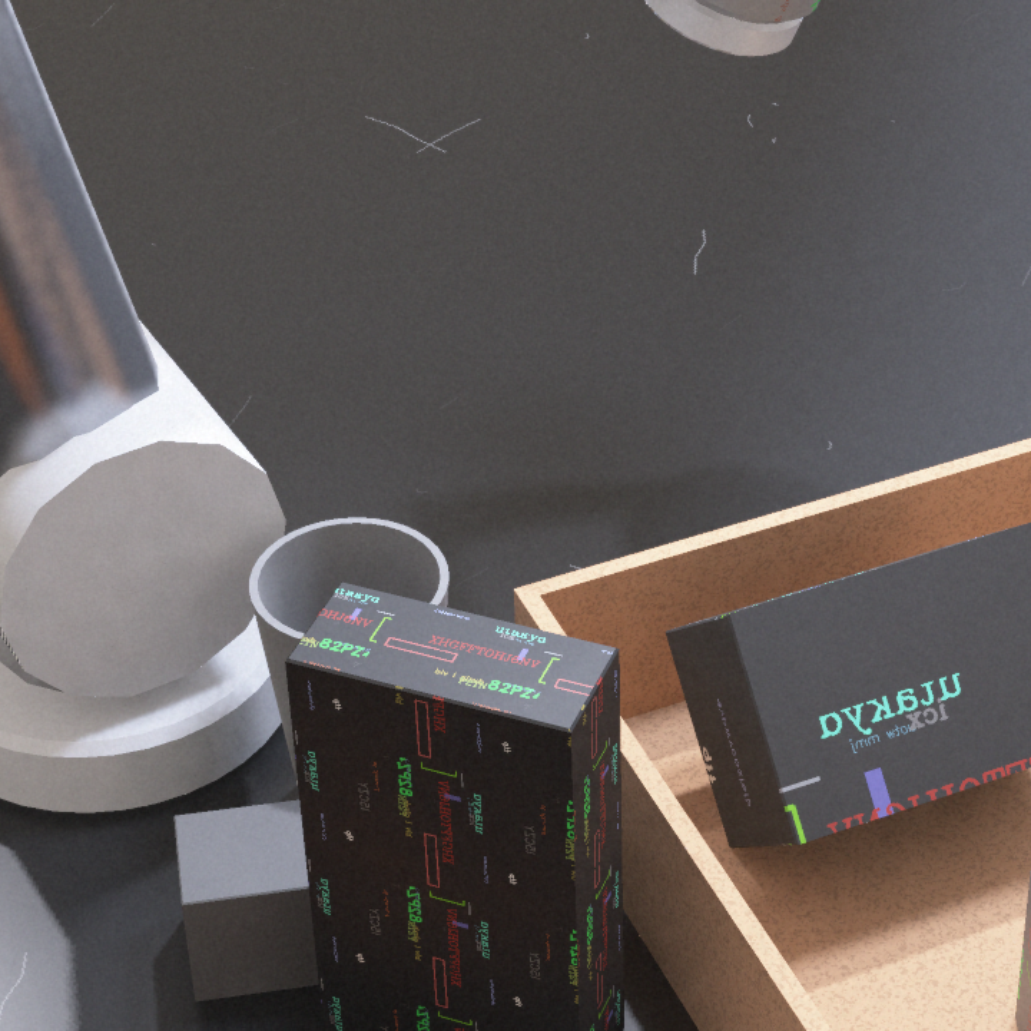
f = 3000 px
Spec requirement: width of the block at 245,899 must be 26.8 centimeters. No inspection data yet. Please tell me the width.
4.2 centimeters

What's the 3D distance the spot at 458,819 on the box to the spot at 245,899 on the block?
11.4 centimeters

